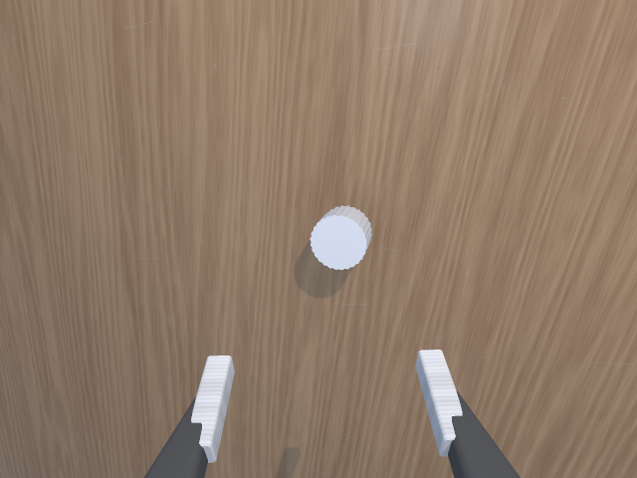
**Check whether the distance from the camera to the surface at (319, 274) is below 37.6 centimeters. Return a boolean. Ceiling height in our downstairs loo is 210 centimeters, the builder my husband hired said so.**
True.

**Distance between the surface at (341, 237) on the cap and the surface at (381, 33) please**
12 centimeters.

